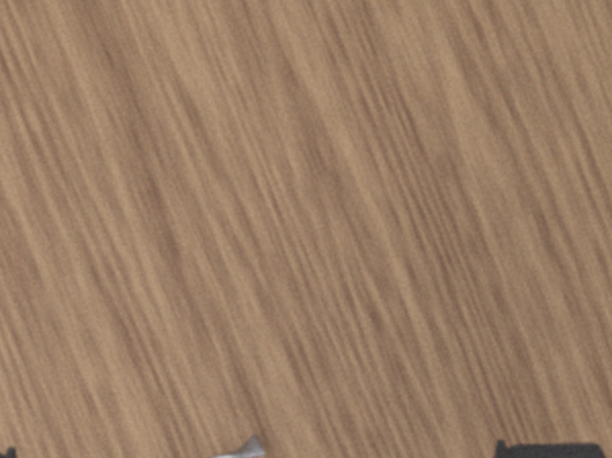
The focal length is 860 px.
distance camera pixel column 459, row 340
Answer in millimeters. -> 368 mm
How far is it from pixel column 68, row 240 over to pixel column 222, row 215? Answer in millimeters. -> 66 mm
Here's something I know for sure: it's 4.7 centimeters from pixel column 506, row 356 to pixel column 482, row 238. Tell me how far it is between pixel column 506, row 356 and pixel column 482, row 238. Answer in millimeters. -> 47 mm
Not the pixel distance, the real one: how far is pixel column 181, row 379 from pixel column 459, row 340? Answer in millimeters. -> 109 mm
